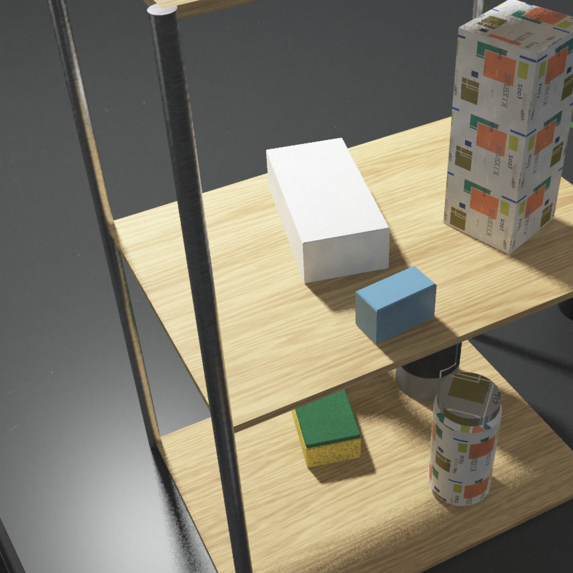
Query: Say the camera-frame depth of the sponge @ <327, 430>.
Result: ~990 millimetres.
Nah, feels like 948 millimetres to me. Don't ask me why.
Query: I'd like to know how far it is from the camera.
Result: ~990 millimetres.
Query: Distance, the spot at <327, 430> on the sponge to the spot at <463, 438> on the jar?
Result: ~172 millimetres.
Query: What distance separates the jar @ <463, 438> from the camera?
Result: ~877 millimetres.
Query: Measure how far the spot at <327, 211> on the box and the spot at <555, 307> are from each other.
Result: ~550 millimetres.
